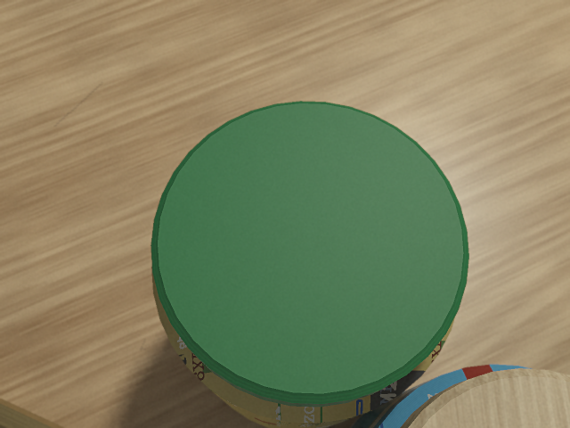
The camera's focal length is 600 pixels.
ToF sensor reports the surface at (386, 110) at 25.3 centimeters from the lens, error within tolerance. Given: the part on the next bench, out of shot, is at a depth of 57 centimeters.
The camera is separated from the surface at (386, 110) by 25.3 centimeters.
